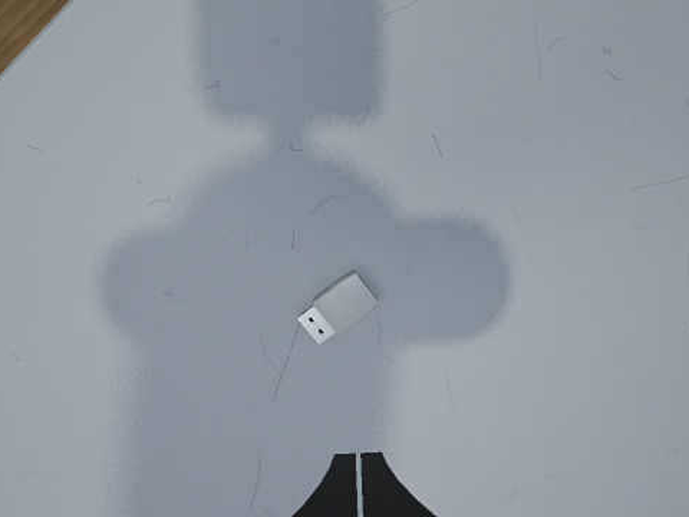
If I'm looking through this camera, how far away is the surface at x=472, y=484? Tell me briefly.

The surface at x=472, y=484 sits 26.8 cm from the camera.

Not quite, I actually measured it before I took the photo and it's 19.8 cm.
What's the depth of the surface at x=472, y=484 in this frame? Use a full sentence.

The range from the camera to the surface at x=472, y=484 is 19.8 cm.

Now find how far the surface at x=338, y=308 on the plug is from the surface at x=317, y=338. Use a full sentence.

Taking depth into account, the surface at x=338, y=308 on the plug and the surface at x=317, y=338 are 1.1 cm apart.

